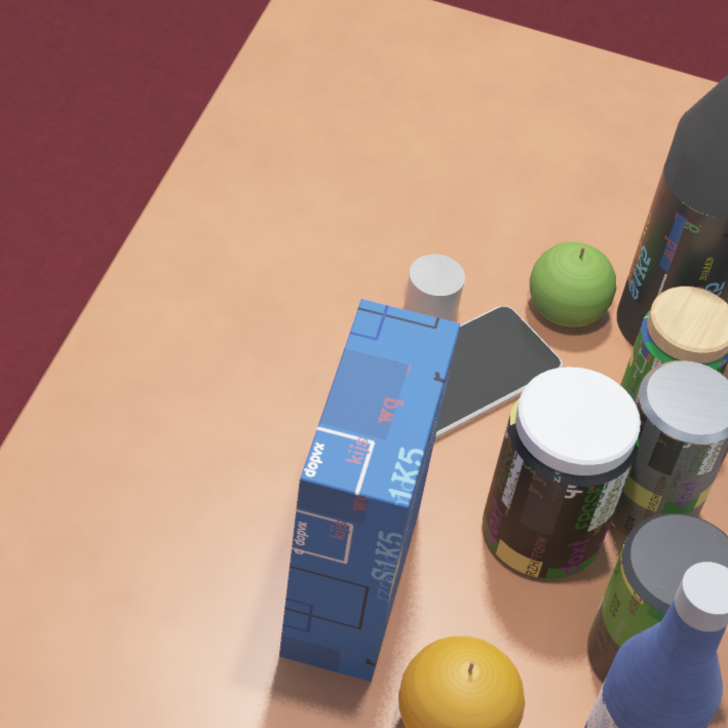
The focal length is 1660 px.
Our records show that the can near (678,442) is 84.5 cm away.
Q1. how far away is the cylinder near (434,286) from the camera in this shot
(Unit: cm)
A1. 98.8 centimeters.

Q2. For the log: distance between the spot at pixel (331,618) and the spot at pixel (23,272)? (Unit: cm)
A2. 112.6 centimeters.

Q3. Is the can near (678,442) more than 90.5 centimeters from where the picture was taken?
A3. No.

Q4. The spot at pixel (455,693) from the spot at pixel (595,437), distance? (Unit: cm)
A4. 14.4 centimeters.

